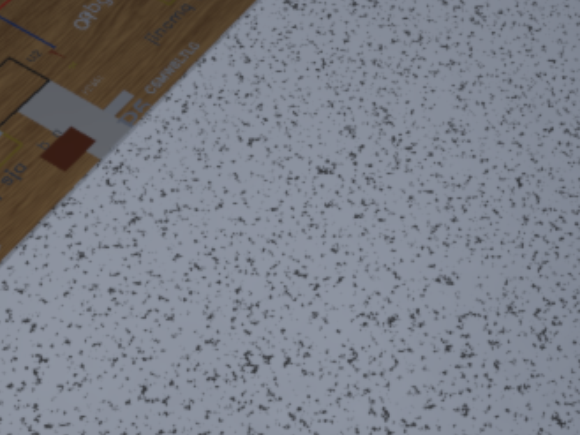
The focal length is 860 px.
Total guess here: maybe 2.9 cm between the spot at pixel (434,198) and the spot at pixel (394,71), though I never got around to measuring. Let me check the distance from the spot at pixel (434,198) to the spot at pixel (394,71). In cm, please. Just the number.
3.2

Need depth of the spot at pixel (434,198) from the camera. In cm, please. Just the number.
16.5

